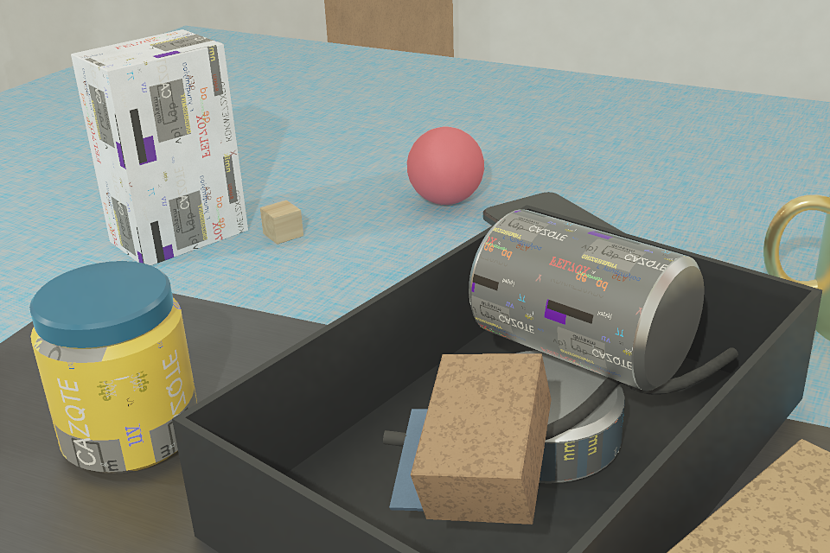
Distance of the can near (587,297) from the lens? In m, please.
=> 0.501
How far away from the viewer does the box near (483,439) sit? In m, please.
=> 0.428
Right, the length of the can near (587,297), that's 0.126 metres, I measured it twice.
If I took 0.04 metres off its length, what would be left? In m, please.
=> 0.086
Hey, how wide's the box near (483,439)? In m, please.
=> 0.057
